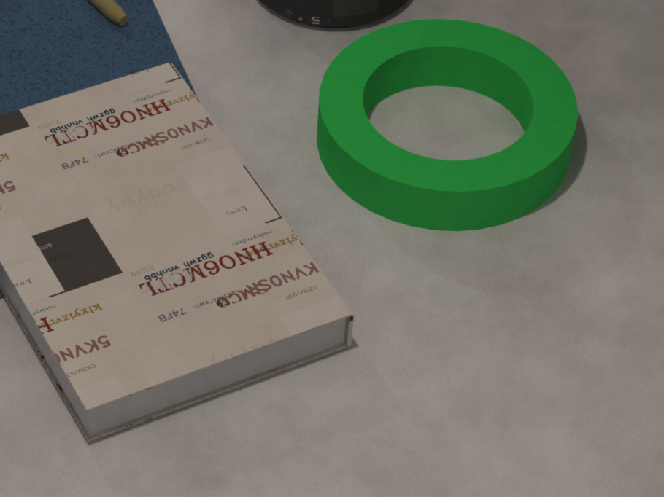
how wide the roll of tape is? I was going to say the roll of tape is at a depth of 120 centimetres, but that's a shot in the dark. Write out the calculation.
Distance from the camera ≈ 95.9 cm
Edge pixels: (318, 117), (574, 133)
Span in pixels = √((574 - 318)² + (133 - 117)²) = 256 px
Focal length ≈ 2180 px
Actual span = distance from the camera × span in pixels / focal length = 95.9 × 256 / 2180 = 11.3 cm
